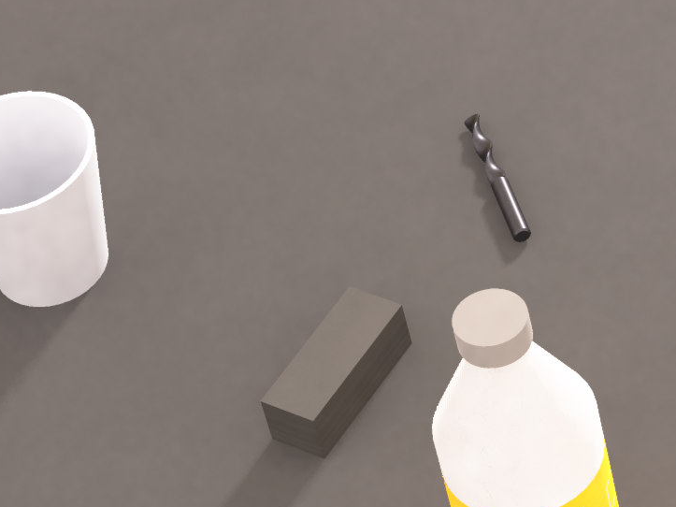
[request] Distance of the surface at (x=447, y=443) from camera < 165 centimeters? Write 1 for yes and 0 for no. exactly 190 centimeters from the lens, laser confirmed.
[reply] 0
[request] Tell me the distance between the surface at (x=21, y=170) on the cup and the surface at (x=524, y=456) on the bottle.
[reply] 56 centimeters
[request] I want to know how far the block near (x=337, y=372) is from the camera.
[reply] 217 centimeters
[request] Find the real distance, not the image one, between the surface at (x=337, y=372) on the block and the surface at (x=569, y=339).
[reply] 15 centimeters
